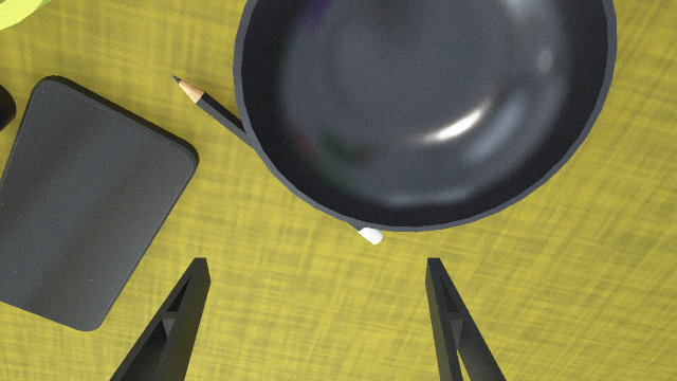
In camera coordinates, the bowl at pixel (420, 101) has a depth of 23.3 centimetres.
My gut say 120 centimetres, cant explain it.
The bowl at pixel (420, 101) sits 23.3 centimetres from the camera.
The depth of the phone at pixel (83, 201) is 26.4 centimetres.
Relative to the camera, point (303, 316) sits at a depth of 32.5 centimetres.
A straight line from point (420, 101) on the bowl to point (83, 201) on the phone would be 17.1 centimetres long.
